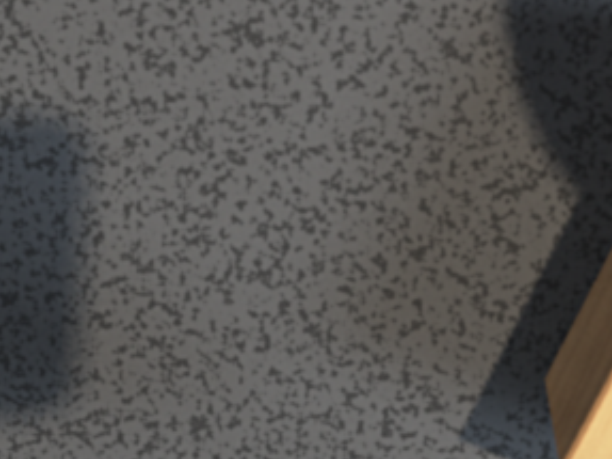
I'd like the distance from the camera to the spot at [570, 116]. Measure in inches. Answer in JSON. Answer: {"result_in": 6}
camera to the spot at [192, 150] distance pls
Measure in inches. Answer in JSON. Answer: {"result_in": 6.3}
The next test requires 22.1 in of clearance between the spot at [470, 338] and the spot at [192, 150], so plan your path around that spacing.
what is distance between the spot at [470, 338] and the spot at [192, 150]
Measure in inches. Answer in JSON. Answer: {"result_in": 1.8}
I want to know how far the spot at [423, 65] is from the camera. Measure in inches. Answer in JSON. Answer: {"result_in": 6}
